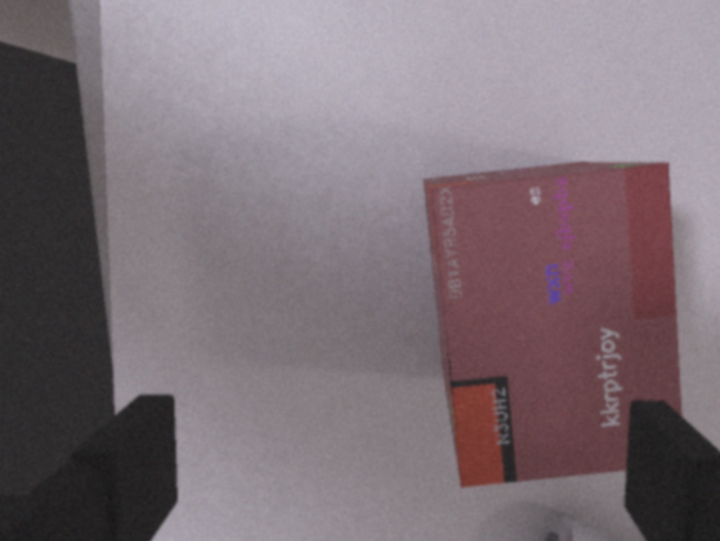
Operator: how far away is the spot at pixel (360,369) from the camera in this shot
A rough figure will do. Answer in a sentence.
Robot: The spot at pixel (360,369) has a depth from the camera of 27 centimetres.
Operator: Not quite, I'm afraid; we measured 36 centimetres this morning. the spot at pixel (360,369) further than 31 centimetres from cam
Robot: Yes.
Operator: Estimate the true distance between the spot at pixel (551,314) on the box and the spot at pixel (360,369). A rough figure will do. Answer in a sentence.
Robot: From the spot at pixel (551,314) on the box to the spot at pixel (360,369) it is 16 centimetres.
